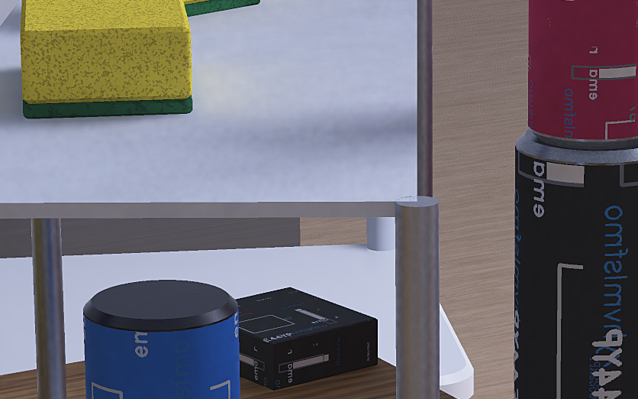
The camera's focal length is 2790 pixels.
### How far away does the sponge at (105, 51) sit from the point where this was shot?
44 in

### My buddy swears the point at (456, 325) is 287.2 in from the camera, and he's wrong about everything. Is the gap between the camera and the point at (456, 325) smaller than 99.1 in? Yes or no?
no

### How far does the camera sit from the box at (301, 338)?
61.5 in

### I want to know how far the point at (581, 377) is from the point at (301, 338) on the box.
17.5 in

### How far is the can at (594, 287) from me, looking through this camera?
44.2 in

